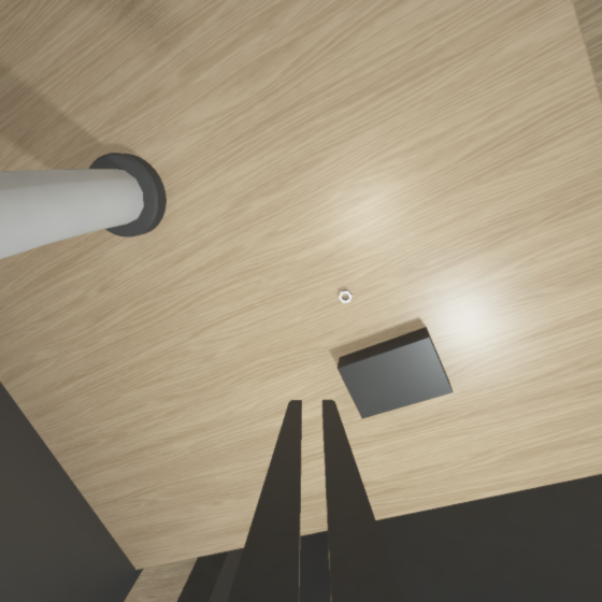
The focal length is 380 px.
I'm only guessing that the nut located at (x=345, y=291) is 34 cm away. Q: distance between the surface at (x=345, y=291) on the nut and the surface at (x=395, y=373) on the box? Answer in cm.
About 10.3 cm apart.
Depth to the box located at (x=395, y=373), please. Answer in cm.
Close to 40.7 cm.
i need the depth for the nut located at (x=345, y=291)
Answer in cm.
41.2 cm.
